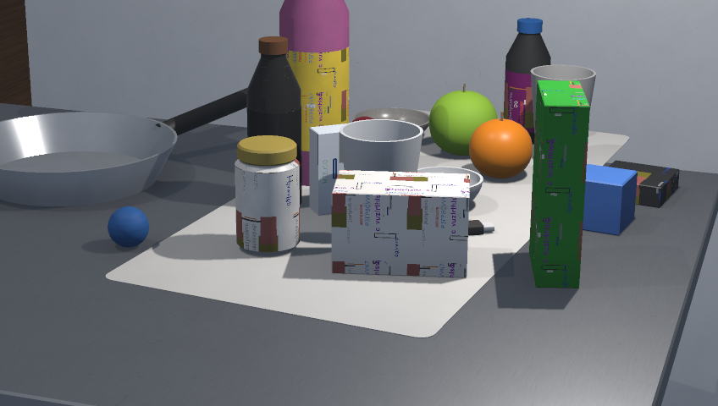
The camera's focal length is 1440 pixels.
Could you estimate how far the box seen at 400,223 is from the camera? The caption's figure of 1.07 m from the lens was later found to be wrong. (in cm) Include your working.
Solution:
Real span ≈ 12.4 cm
Edges: (332, 221), (467, 225)
Span in pixels = sqrt((467 - 332)^2 + (225 - 221)^2) = 135 px
Depth = focal length * real span / span in pixels = 1440 * 12.4 / 135 = 132.3 cm
